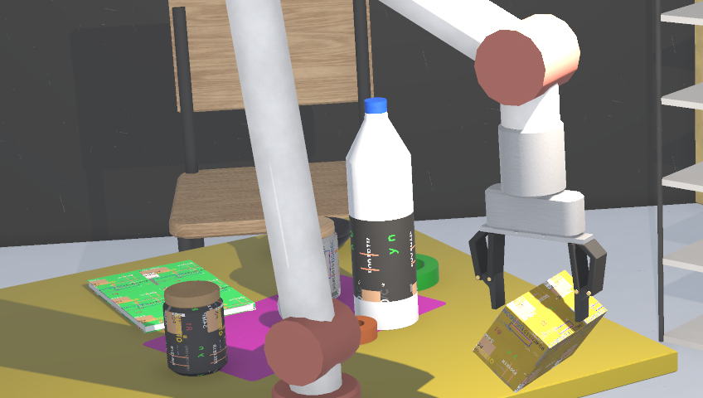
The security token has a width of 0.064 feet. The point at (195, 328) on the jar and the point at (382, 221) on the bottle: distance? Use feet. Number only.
1

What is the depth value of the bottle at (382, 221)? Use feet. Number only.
8.2

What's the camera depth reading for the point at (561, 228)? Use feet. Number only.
6.6

